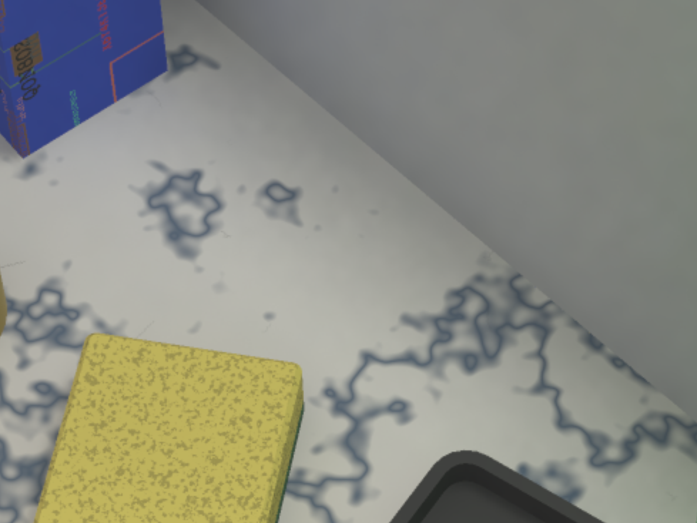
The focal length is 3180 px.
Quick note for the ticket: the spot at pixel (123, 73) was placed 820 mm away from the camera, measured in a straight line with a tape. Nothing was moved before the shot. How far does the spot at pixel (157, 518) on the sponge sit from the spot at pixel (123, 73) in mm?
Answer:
136 mm
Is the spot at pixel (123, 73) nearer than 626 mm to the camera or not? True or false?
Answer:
False
